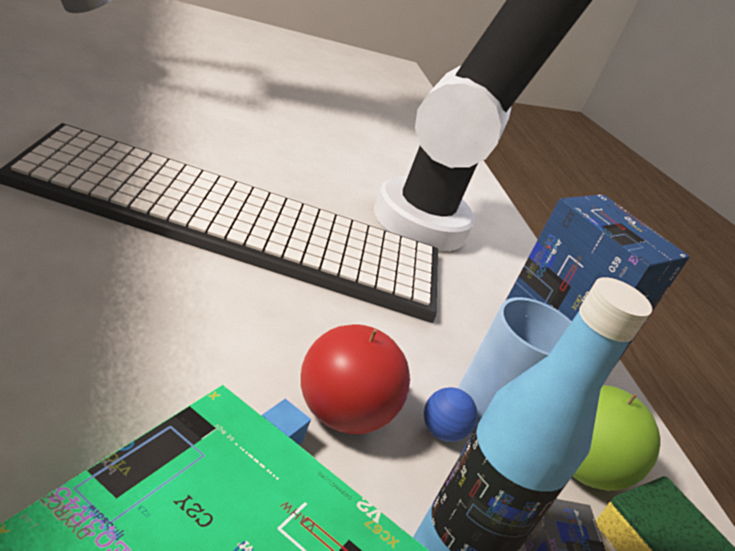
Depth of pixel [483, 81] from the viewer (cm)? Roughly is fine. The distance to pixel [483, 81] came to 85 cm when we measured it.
85 cm
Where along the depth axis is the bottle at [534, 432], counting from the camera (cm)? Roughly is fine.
44 cm
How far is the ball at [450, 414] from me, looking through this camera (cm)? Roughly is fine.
64 cm
